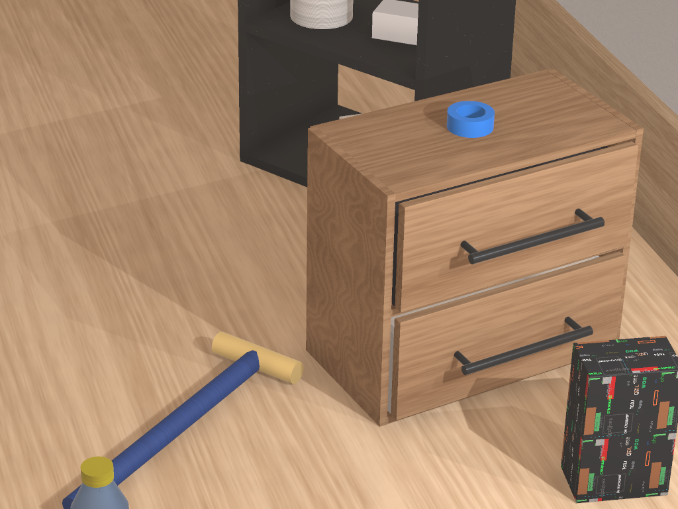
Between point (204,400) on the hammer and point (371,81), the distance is 0.88 m.
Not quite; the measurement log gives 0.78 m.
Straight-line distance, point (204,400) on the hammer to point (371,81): 0.78 m.
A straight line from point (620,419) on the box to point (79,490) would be 0.49 m long.
